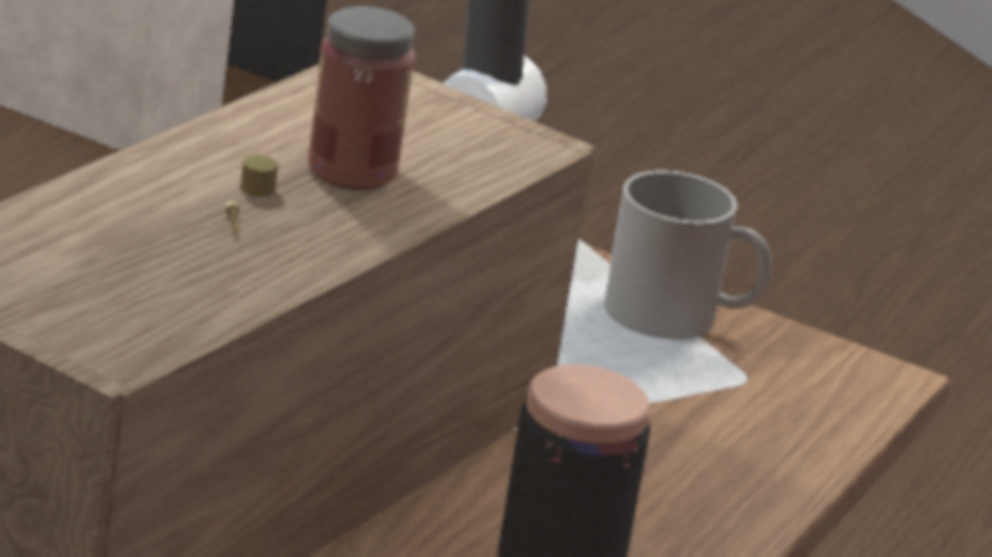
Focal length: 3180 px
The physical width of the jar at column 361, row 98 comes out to 0.06 metres.
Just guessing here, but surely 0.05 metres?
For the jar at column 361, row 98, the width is 0.06 metres.
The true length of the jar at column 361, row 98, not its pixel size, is 0.12 metres.
